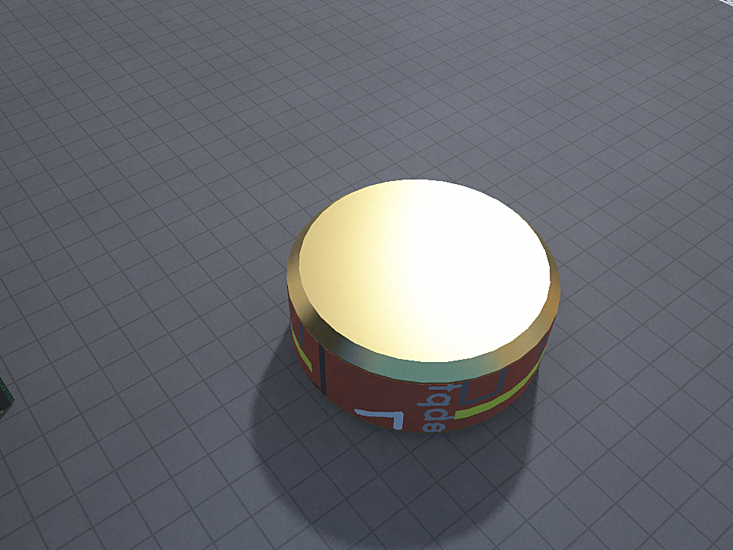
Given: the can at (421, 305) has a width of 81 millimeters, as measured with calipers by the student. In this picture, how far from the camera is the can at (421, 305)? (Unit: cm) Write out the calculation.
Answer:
Actual span = 8.1 cm (from the question)
Endpoints: (288, 262), (544, 347)
Span in the image = √((544 − 288)² + (347 − 262)²) = 270 px
Focal length ≈ 710 px
Distance from the camera = focal length × actual span ÷ span in the image = 710 × 8.1 ÷ 270 = 21.3 cm
